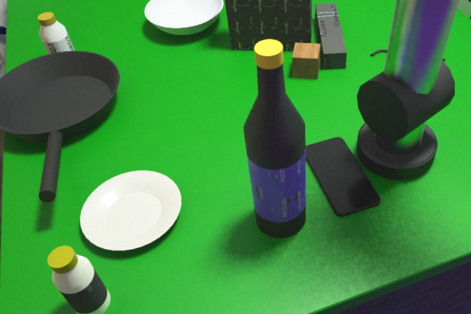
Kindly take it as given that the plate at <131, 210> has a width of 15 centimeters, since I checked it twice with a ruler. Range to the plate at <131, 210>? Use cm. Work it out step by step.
Real size ≈ 15.0 cm (your figure)
Endpoints: (84, 233), (176, 187)
Size in the image = √((176 − 84)² + (233 − 187)²) = 103 px
Focal length ≈ 490 px
Depth = focal length × real size ÷ size in the image = 490 × 15.0 ÷ 103 = 71.4 cm
